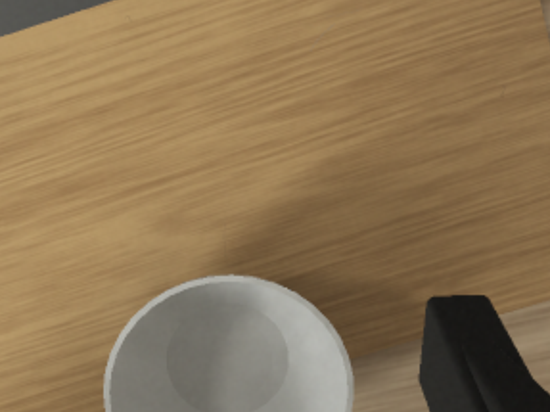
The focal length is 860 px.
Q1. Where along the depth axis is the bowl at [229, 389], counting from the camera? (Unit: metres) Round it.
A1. 0.46 m

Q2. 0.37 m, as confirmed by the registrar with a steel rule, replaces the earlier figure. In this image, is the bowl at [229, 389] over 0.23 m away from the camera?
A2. yep

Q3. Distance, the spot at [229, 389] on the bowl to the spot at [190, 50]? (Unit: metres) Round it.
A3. 0.14 m

